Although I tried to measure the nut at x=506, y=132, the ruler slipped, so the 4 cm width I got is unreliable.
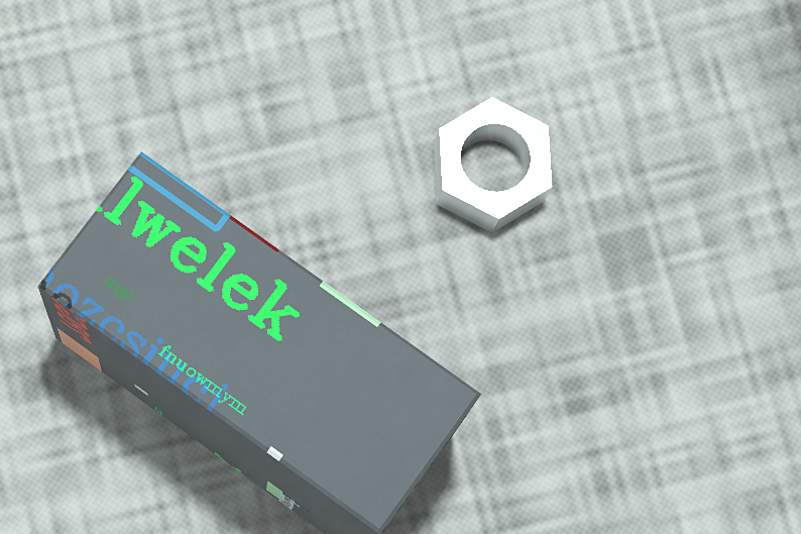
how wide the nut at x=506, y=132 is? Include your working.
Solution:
Distance from the camera ≈ 52.4 cm
Edge pixels: (437, 136), (547, 193)
Size in pixels = √((547 - 437)² + (193 - 136)²) = 124 px
Focal length ≈ 2250 px
Actual size = distance from the camera × size in pixels / focal length = 52.4 × 124 / 2250 = 2.9 cm
